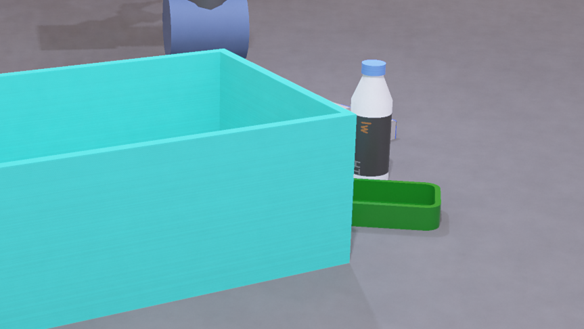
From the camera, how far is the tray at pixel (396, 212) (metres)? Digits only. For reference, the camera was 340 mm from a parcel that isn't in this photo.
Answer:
1.49
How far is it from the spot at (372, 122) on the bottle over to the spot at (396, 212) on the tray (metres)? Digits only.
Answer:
0.15
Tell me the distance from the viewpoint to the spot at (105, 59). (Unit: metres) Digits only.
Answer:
2.18
